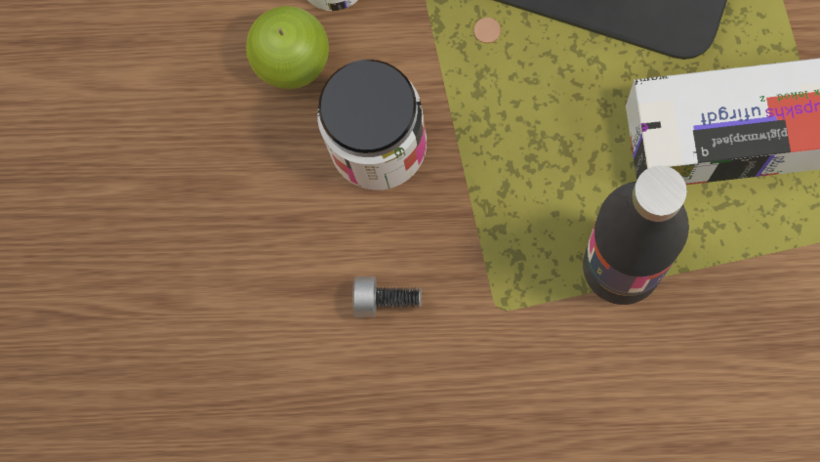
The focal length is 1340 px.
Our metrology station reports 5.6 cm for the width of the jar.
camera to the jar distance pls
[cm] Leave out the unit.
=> 73.8
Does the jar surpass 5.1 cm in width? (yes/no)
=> yes
